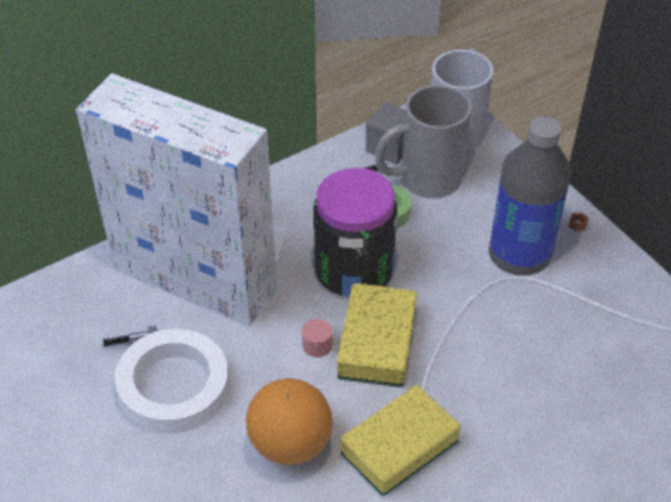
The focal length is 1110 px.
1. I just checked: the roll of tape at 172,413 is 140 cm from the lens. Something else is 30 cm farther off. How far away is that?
It works out to 170 cm.
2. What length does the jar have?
The longest visible dimension of the jar is 15 cm.
